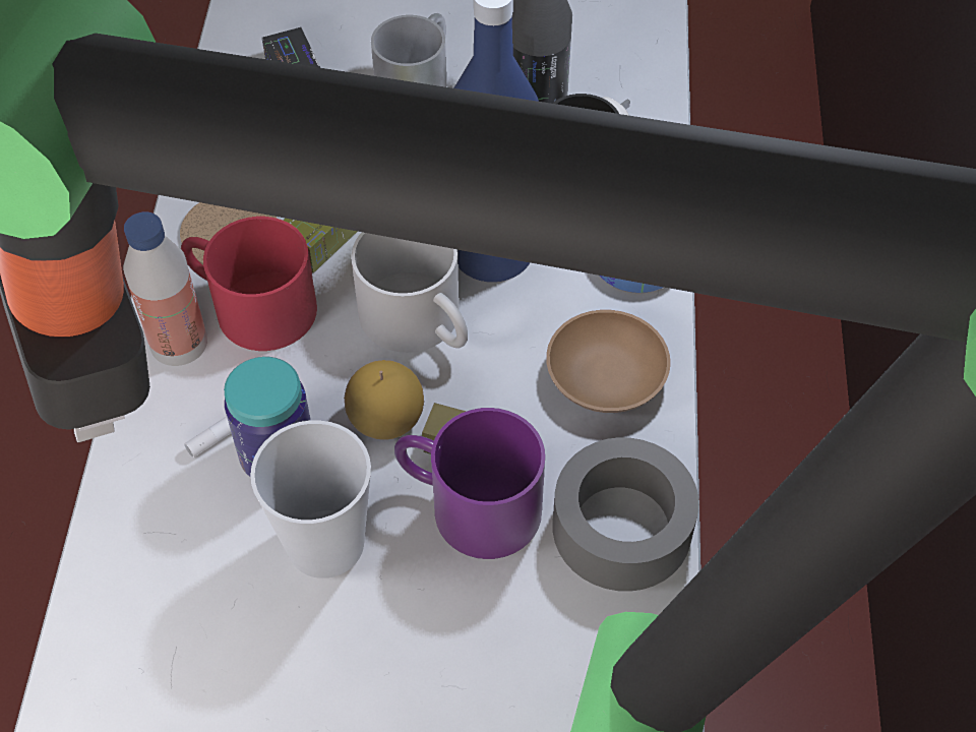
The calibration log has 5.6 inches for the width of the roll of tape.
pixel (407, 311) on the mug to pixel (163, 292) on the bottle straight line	10.3 inches.
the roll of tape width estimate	5.6 inches.
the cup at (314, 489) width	4.3 inches.
